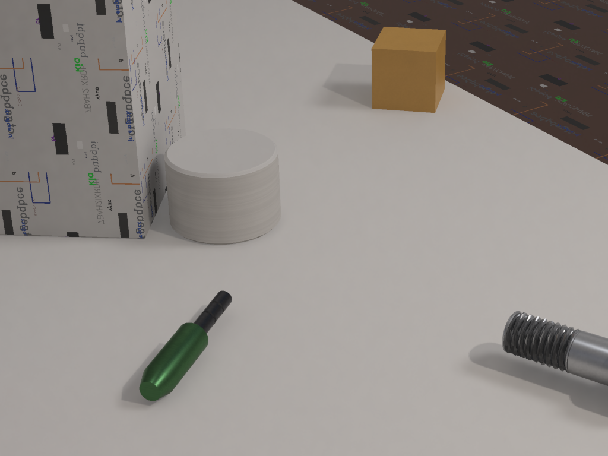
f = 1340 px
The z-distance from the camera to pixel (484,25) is 269.8 cm.
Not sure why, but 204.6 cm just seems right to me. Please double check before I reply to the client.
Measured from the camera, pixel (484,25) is 269.8 cm away.
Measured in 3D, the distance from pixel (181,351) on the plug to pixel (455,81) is 201.9 cm.
